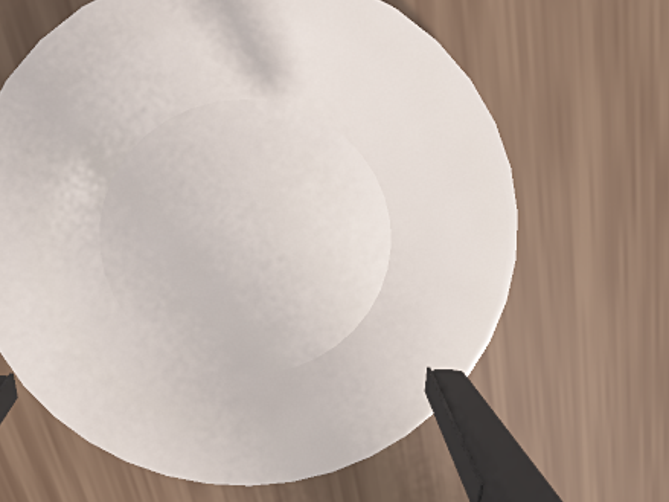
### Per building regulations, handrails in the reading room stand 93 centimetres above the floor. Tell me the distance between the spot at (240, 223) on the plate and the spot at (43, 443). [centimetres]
11.5

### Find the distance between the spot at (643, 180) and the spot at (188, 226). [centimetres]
15.3

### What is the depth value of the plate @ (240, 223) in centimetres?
19.3

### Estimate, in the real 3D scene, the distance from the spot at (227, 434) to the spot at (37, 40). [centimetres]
14.3

